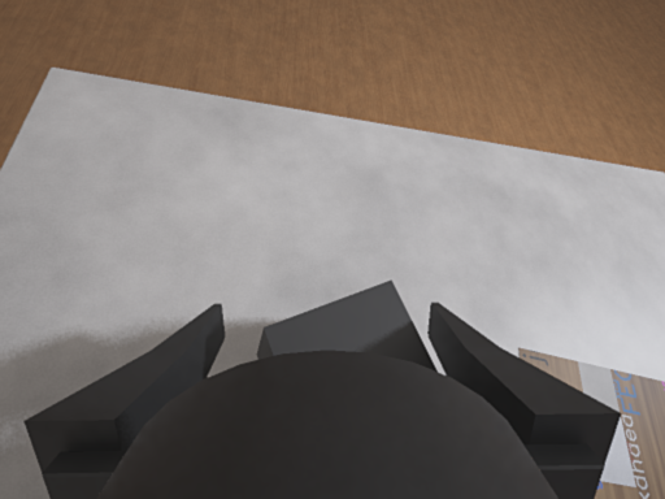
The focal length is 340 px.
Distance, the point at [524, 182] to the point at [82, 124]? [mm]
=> 320
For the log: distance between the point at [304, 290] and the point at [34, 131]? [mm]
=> 182
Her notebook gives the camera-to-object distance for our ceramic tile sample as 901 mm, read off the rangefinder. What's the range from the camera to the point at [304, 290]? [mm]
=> 194
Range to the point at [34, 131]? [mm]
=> 196
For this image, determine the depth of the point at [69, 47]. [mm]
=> 1162
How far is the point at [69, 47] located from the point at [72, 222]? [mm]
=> 1421
